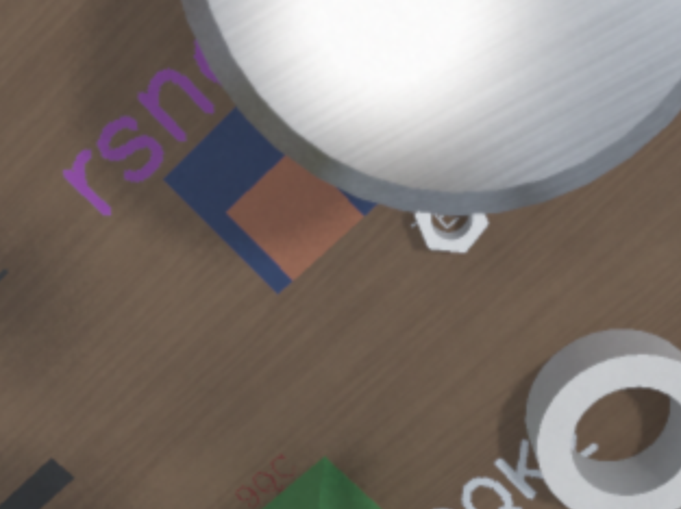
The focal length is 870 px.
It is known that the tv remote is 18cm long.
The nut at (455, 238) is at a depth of 22.2cm.
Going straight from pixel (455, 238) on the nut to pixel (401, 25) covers 11.7cm.
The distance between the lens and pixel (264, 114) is 11.5cm.
